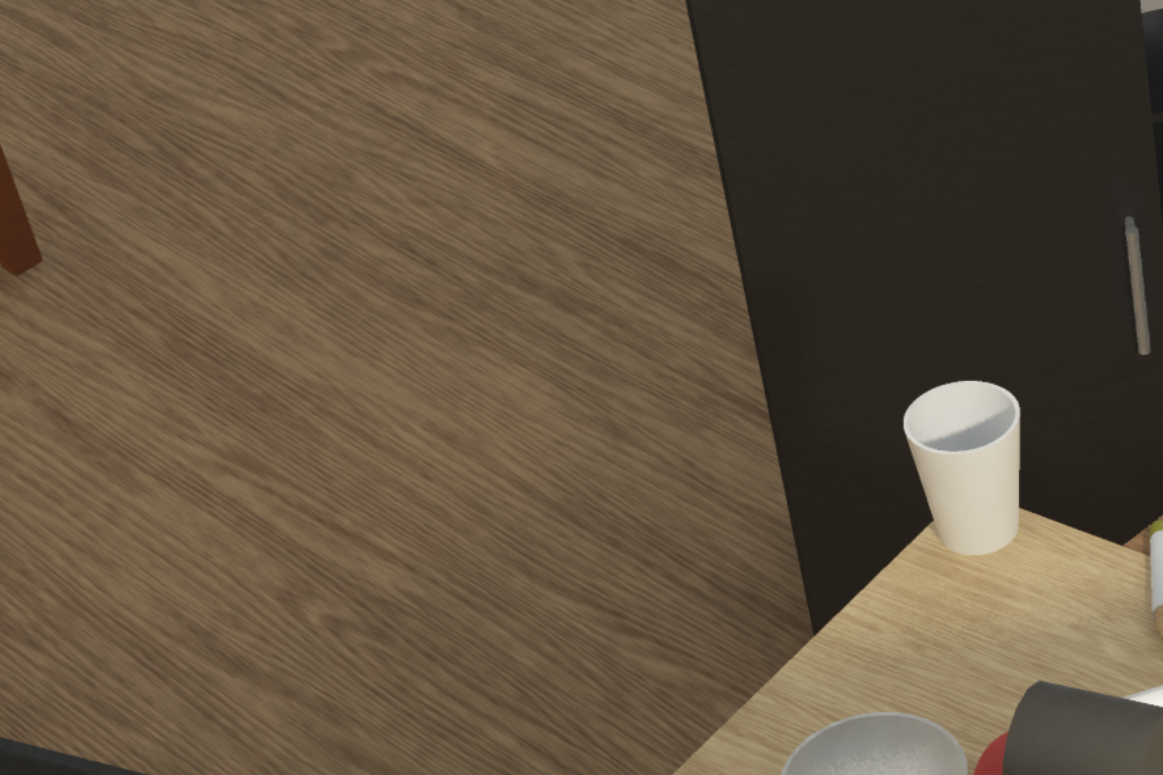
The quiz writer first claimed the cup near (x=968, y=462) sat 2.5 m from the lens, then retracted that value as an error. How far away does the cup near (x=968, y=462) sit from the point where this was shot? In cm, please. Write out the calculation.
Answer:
True size ≈ 11.6 cm
Opposite edges: (961, 381), (961, 553)
Size in pixels = 553 - 381 = 172 px
Focal length ≈ 3260 px
Depth = focal length * true size / size in pixels = 3260 * 11.6 / 172 = 219.9 cm
